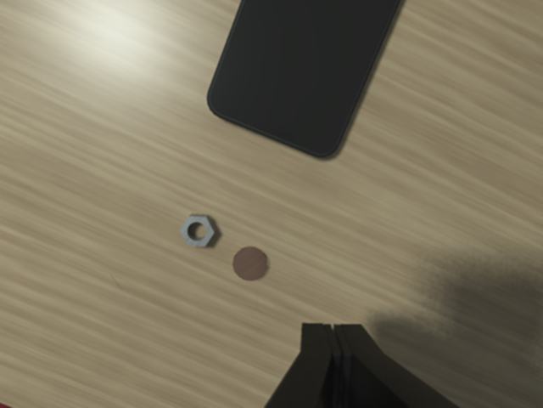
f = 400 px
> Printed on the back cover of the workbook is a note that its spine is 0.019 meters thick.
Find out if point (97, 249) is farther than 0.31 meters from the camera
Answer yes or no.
No.
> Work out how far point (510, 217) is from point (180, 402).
0.22 meters.
